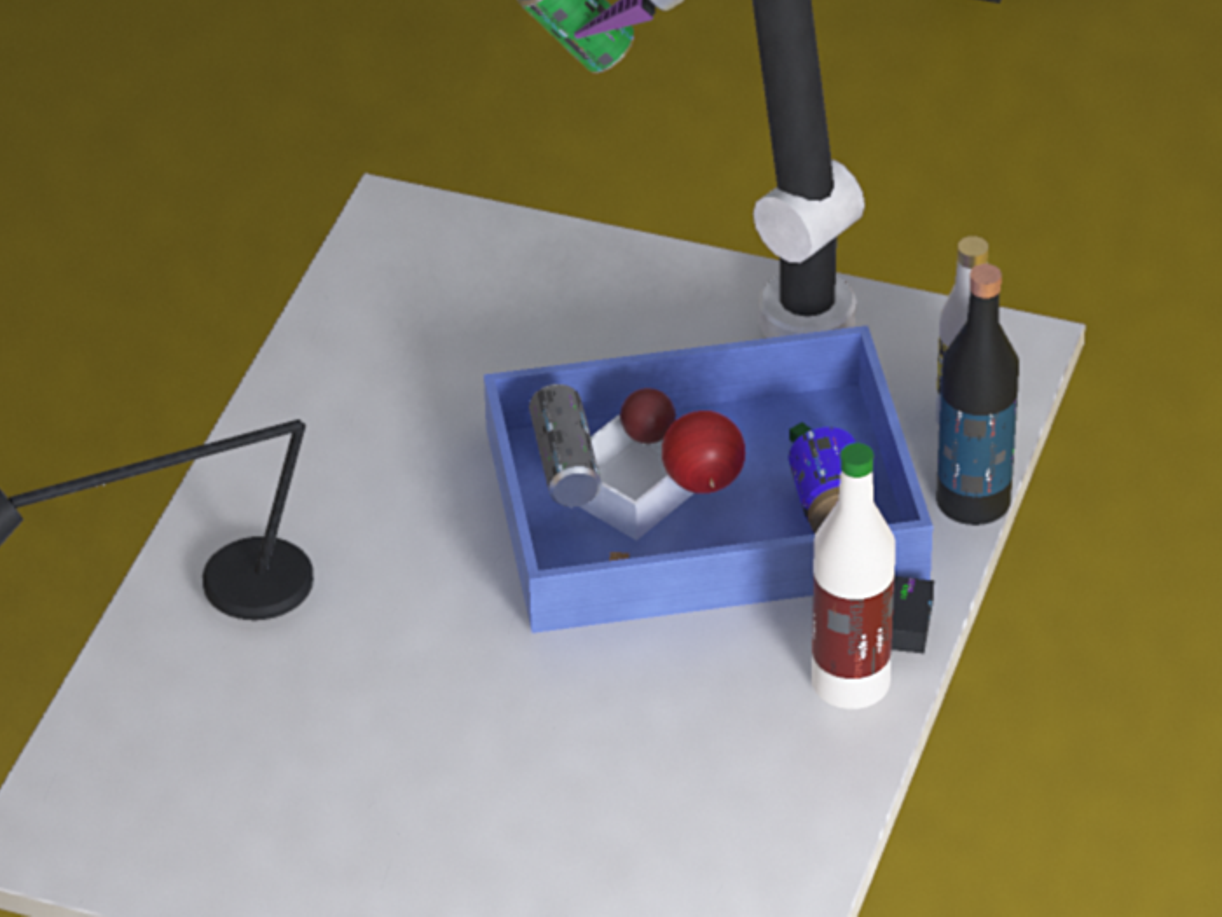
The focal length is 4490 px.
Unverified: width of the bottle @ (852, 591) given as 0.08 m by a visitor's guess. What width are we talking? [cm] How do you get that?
Depth ≈ 423.0 cm
Edges: (813, 575), (892, 577)
Apparent size = √((892 − 813)² + (577 − 575)²) = 79 px
Physical size = depth × apparent size ÷ focal length = 423.0 × 79 ÷ 4490 = 7.4 cm
